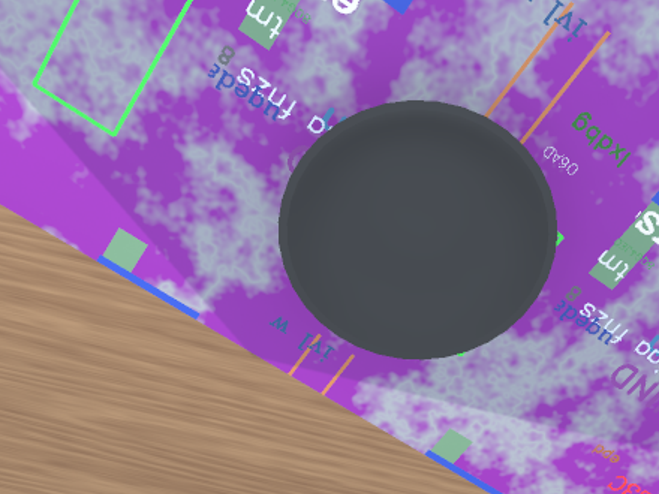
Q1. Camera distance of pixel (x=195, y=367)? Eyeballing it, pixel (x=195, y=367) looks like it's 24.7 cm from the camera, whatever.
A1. The depth is 26.8 cm.

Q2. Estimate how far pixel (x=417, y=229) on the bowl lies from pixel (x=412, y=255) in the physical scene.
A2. roughly 1 cm

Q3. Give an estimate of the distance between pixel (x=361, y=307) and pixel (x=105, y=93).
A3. Estimated: 11.6 cm.

